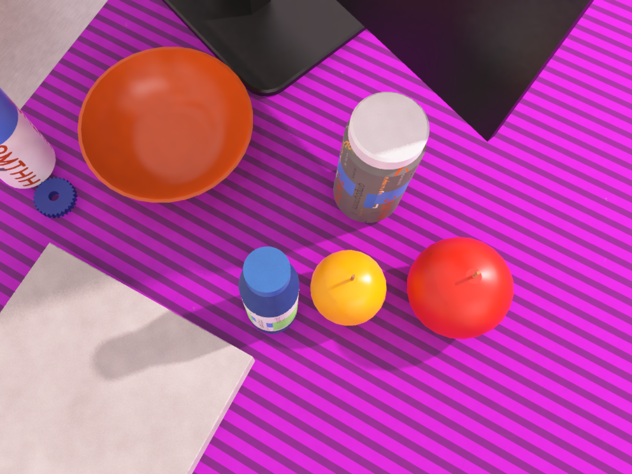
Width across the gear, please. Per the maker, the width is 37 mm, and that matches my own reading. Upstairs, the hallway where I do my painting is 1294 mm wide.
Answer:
37 mm.
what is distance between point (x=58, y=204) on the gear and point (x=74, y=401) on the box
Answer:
181 mm.
